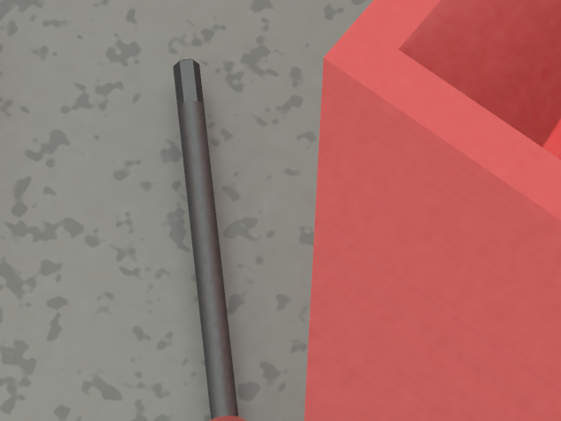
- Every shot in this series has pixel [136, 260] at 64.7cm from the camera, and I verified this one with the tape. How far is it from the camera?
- 64.7cm.
